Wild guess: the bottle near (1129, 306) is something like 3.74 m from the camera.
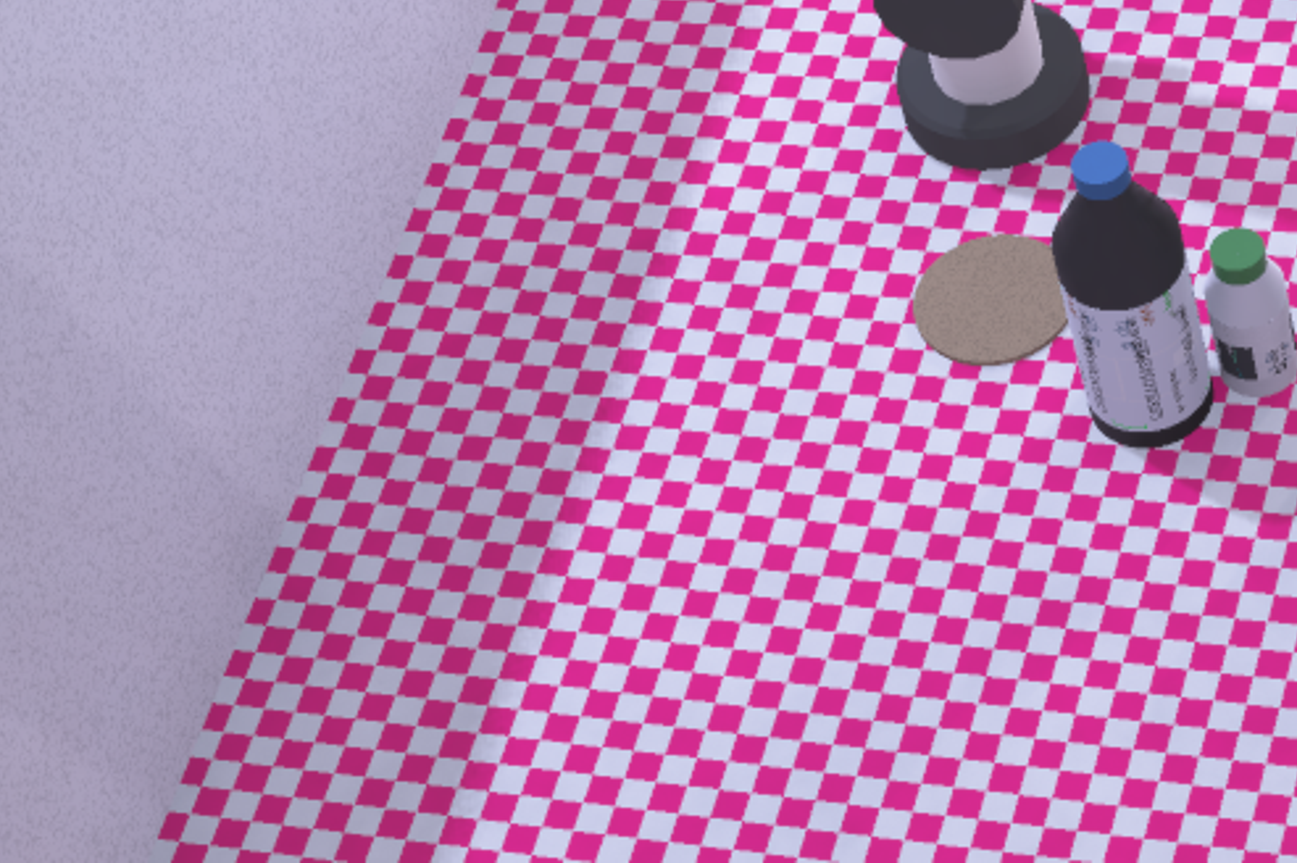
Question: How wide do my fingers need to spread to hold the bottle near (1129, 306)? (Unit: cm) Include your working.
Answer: Depth ~ 272.4 cm
Opposite edges: (1067, 307), (1190, 281)
Apparent size = sqrt((1190 - 1067)**2 + (307 - 281)**2) = 126 px
Focal length ~ 5120 px
True size = depth * apparent size / focal length = 272.4 * 126 / 5120 = 6.7 cm
